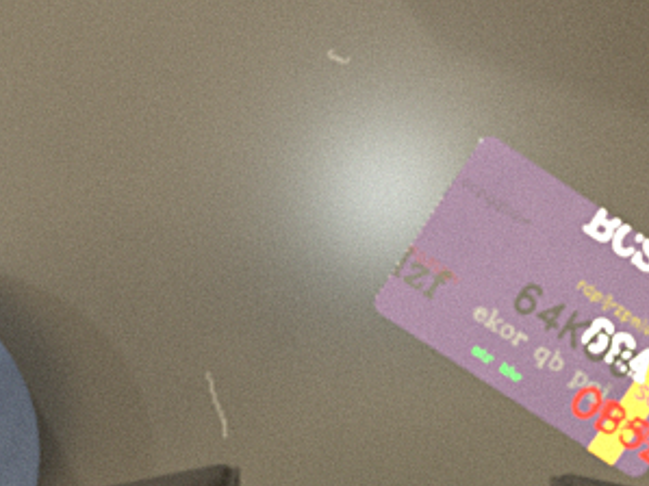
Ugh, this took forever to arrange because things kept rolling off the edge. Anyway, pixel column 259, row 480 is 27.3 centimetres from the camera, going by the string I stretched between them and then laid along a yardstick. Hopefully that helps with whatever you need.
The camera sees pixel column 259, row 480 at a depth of 27.3 centimetres.
